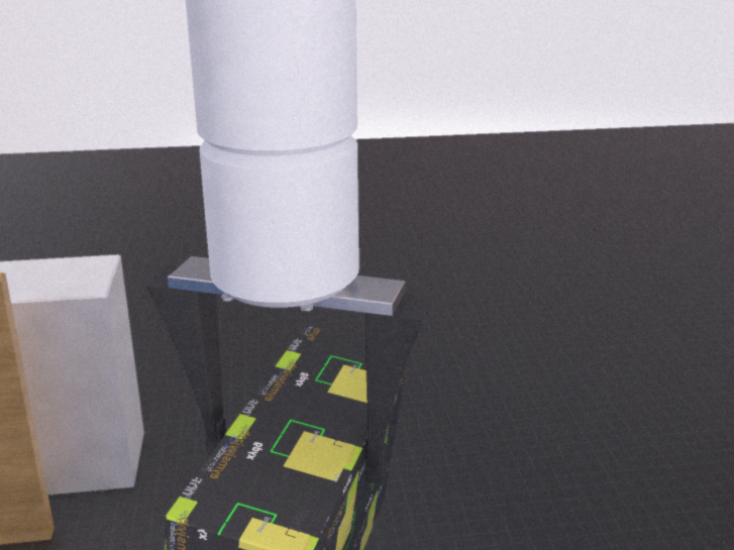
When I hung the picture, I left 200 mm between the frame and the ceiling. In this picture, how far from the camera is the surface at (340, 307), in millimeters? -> 364
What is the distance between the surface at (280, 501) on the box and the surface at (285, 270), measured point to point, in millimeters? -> 93
